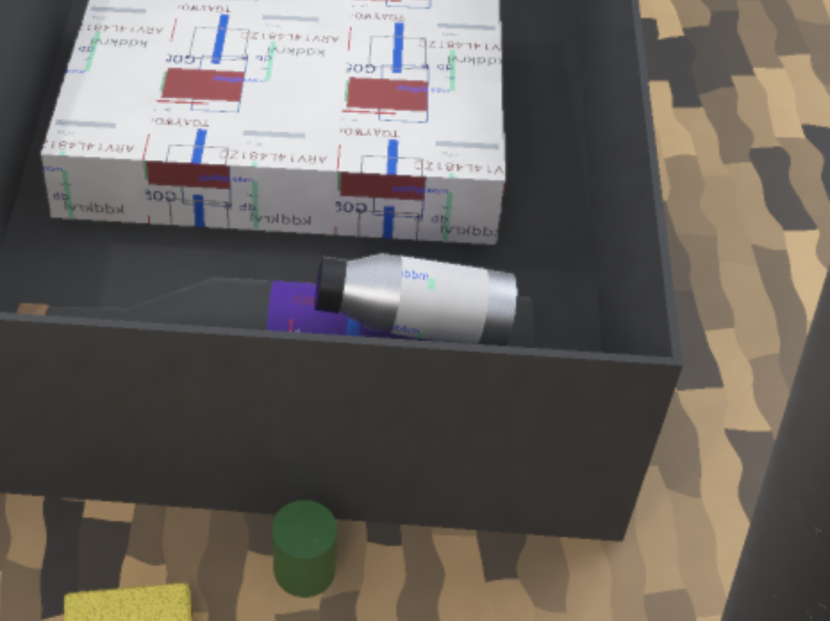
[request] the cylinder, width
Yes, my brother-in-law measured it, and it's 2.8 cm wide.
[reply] 2.8 cm, going by the figure you gave.
